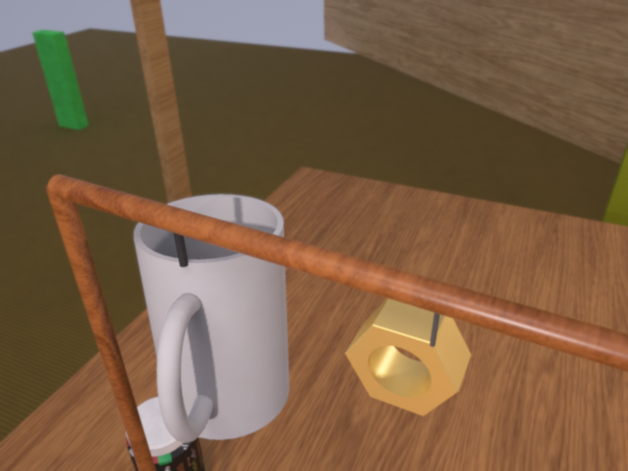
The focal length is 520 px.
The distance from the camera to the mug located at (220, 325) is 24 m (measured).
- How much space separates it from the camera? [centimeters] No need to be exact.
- 24 m can't be right. It looks like about 24 centimetres.
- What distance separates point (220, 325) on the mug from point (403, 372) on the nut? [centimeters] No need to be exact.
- Roughly 9 centimetres.
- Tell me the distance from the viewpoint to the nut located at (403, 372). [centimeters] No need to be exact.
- Roughly 21 centimetres.
